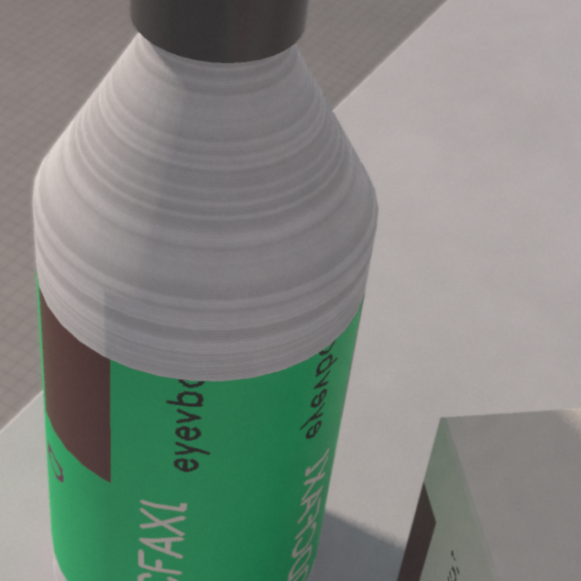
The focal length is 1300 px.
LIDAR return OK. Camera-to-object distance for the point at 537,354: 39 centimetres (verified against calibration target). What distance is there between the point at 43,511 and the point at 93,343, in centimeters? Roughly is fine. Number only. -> 11
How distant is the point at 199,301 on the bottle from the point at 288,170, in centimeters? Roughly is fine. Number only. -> 3
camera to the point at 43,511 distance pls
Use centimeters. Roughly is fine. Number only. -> 33
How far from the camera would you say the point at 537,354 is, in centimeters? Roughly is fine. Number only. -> 39
